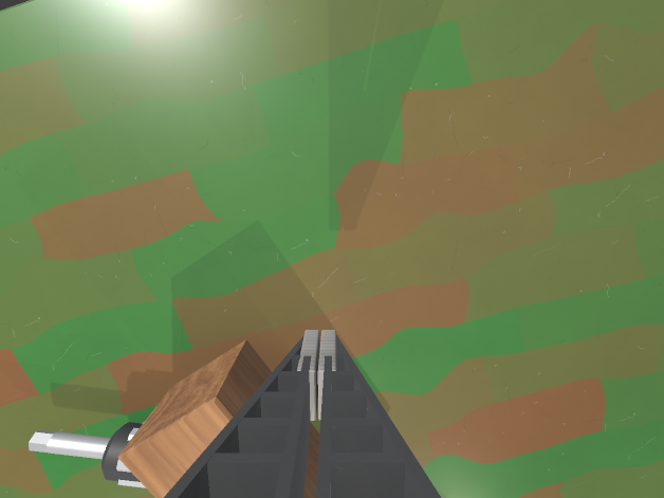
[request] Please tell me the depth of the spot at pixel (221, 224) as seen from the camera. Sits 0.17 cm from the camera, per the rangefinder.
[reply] Roughly 0.168 m. The 0.17 cm figure must have the wrong number or unit.
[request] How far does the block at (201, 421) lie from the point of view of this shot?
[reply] 0.135 m
